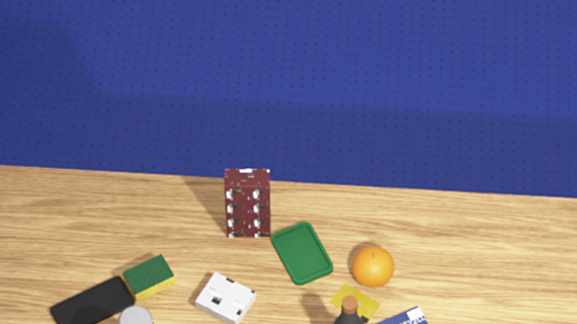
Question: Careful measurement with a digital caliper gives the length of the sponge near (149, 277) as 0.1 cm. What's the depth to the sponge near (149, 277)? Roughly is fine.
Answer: 4 m

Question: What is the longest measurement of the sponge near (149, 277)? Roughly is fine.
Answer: I think there's been a mix-up: it looks like 0.1 m, not 0.1 cm.

